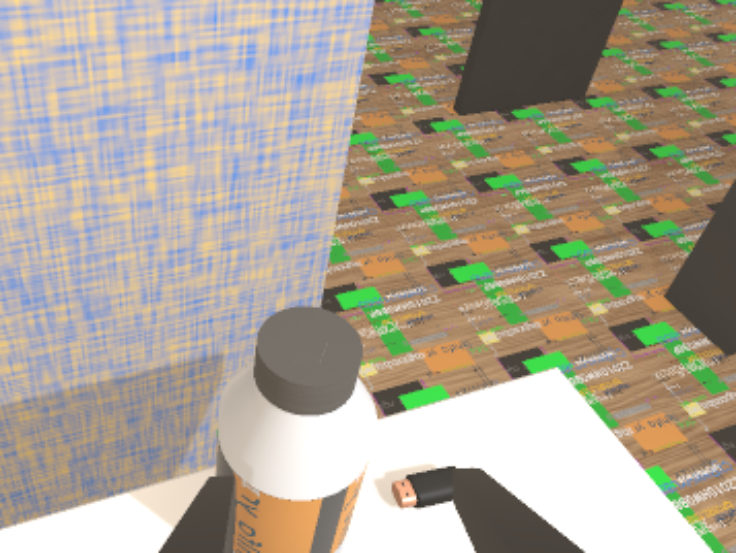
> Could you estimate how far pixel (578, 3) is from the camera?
roughly 183.4 cm
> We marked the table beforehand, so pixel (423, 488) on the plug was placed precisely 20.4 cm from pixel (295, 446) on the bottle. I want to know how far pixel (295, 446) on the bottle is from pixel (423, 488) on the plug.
20.4 cm
